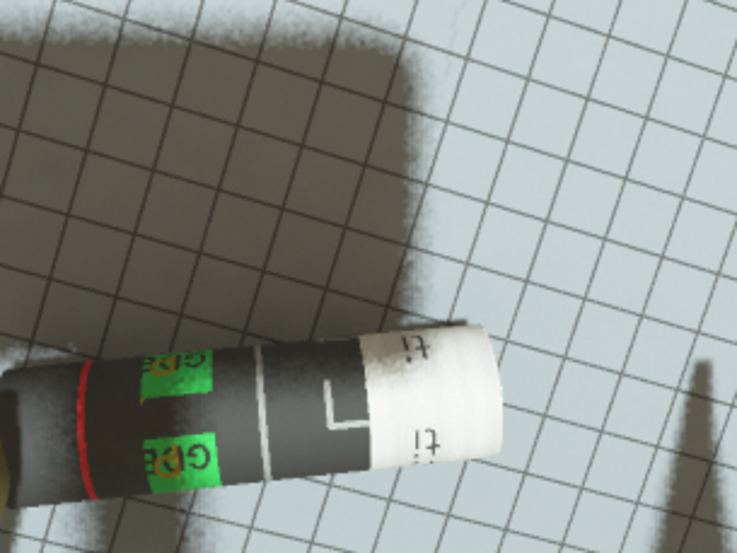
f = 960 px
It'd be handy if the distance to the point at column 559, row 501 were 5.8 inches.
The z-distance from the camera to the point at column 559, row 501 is 5.9 inches.
